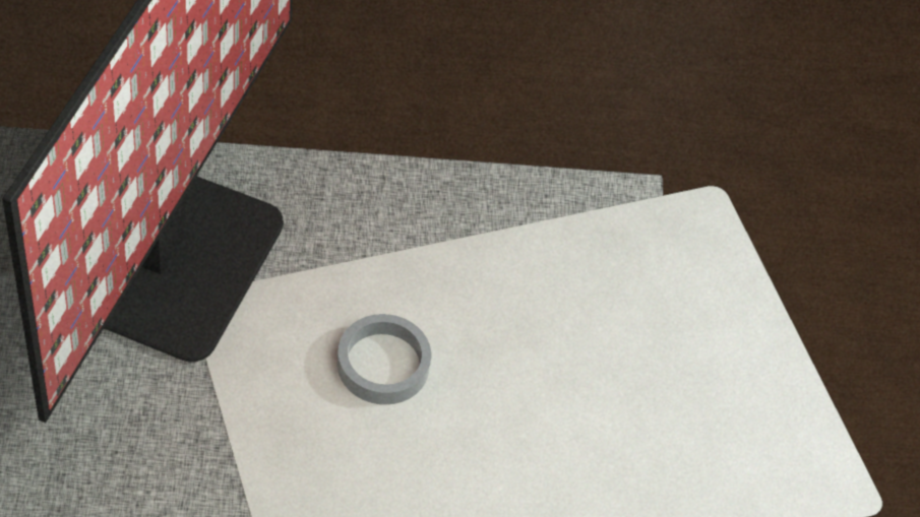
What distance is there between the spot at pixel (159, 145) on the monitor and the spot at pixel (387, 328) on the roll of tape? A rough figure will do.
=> 0.3 m
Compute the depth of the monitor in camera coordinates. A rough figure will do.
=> 1.8 m
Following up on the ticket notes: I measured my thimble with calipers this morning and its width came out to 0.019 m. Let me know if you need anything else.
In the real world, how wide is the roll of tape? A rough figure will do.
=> 0.1 m
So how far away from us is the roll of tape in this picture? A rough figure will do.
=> 2 m
